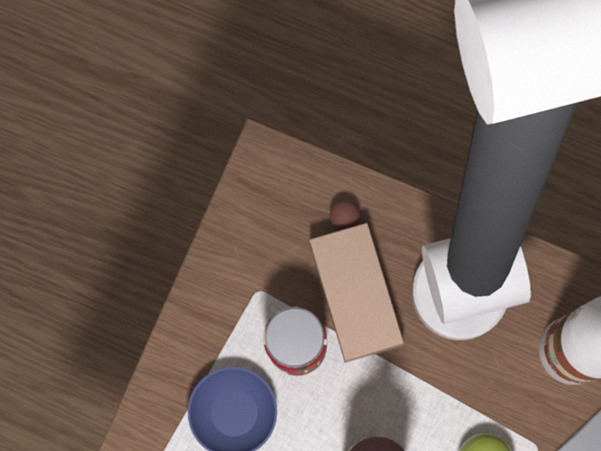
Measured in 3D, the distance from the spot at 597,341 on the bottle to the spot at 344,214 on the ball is 0.39 m.
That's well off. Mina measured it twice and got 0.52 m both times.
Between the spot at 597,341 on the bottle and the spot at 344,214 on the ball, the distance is 0.52 m.
